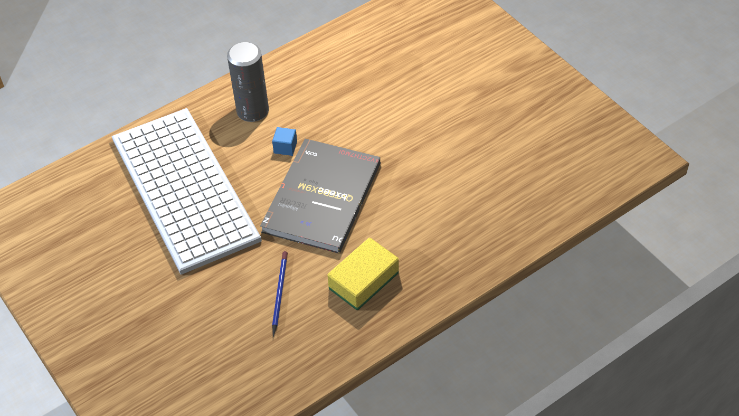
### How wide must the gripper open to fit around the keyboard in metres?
0.13 metres.

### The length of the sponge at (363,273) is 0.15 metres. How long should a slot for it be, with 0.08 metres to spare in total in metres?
0.23 metres.

